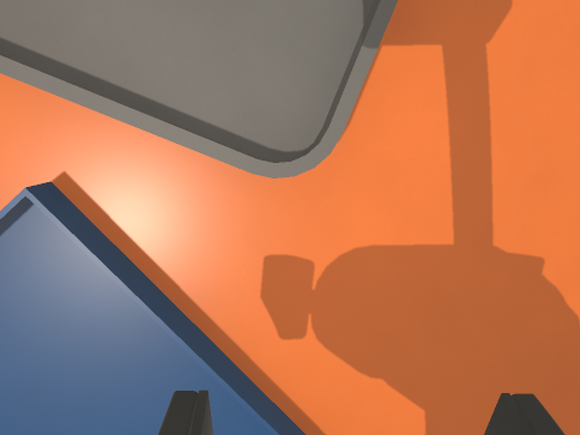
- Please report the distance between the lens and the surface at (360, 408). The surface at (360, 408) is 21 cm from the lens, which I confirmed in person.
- 21 cm.
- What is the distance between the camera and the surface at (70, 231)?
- 16.6 cm.
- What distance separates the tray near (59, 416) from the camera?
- 19.7 cm.
